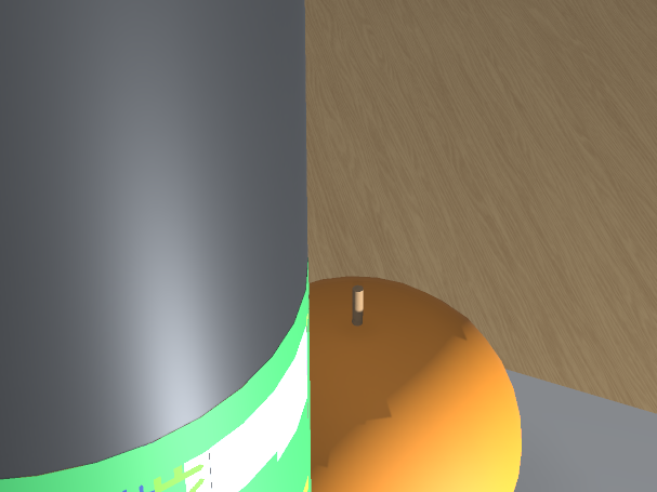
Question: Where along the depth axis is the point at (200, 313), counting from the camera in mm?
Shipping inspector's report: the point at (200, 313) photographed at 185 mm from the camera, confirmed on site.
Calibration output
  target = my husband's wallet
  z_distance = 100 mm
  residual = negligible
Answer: 185 mm

